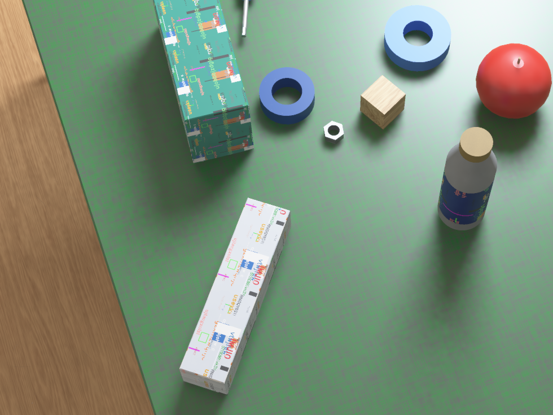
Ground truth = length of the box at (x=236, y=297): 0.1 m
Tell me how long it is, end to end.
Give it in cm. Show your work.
Real span = 10.0 cm (given)
So the length is 10.0 cm.
